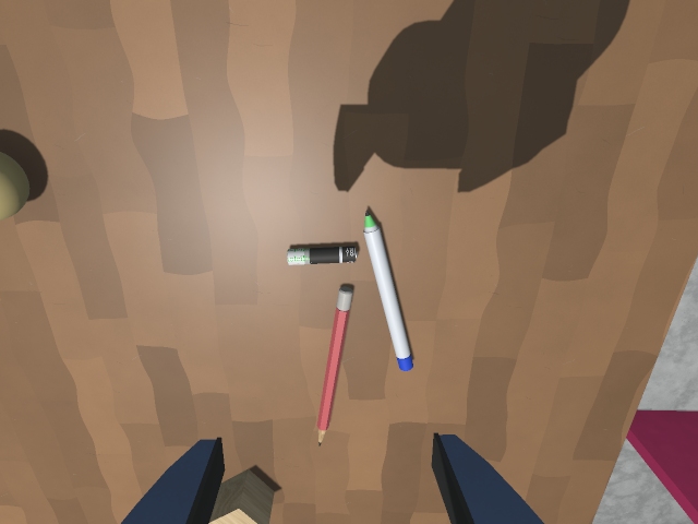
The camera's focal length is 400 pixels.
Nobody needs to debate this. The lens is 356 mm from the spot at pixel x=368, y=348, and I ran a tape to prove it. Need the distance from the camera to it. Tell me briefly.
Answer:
356 mm, as you mentioned.
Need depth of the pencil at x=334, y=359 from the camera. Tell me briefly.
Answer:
Depth: 347 mm.
